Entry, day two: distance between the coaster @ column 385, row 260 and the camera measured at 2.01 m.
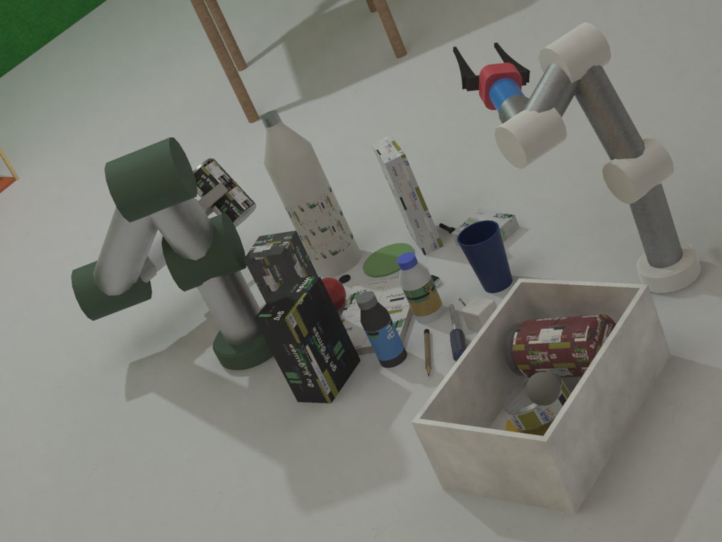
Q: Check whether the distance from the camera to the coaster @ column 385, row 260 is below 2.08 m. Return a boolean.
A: true
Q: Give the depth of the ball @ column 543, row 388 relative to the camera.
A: 1.44 m
